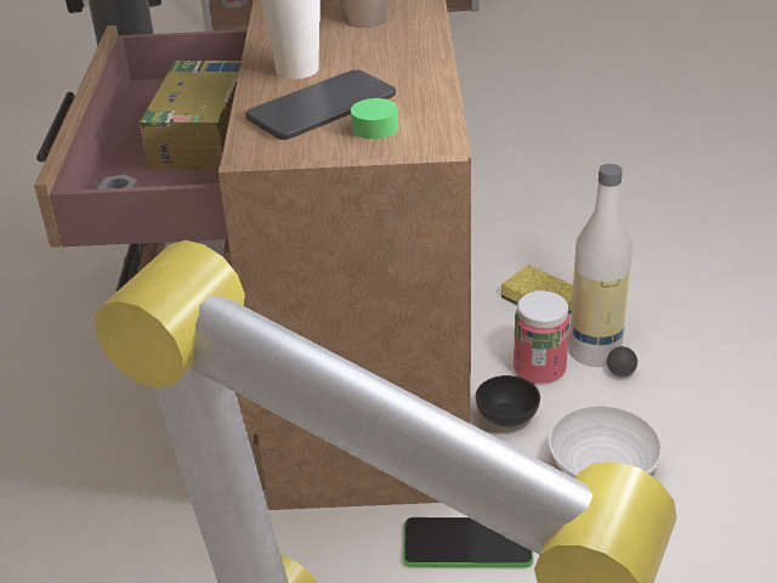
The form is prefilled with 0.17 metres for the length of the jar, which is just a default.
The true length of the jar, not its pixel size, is 0.13 metres.
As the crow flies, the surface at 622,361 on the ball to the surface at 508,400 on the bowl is 0.17 metres.
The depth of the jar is 1.52 metres.
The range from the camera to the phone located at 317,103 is 1.21 metres.
